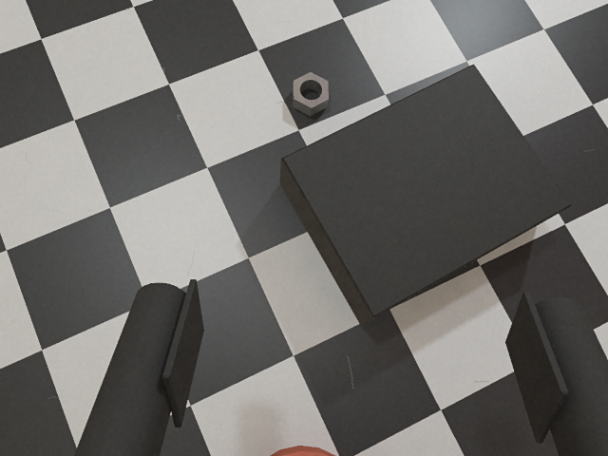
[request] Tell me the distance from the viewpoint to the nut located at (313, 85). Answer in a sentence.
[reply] It's about 26.1cm away.
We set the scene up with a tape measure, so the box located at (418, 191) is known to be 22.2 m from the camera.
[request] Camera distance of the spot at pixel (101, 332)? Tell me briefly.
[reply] Roughly 23cm.
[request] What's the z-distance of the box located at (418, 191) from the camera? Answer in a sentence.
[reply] That 22.2 m doesn't fit this picture. I'd estimate 22.2cm.
